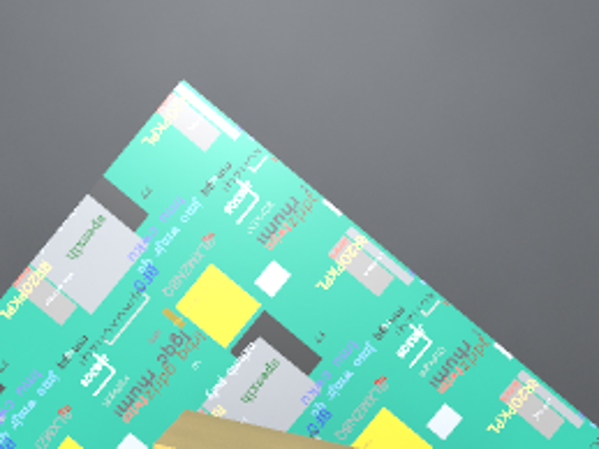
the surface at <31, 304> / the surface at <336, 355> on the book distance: 7.1 centimeters
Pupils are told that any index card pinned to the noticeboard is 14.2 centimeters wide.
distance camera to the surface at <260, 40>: 30 centimeters
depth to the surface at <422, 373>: 27.6 centimeters
